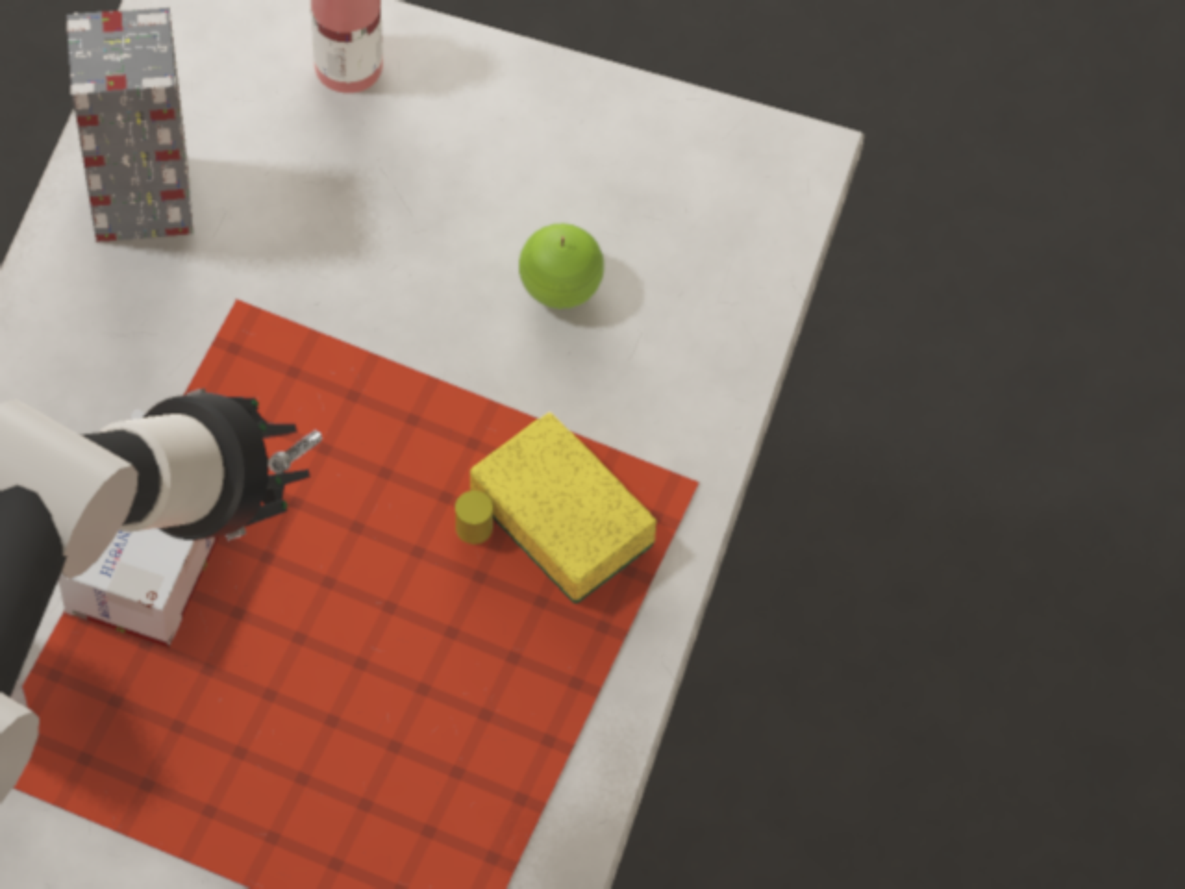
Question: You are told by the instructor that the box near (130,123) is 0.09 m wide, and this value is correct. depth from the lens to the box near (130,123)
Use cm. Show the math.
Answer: True span = 9.0 cm (your figure)
Edges: (78, 130), (183, 118)
Span in pixels = √((183 - 78)² + (130 - 118)²) = 106 px
Focal length ≈ 3930 px
Depth = focal length · true span / span in pixels = 3930 · 9.0 / 106 = 333.7 cm
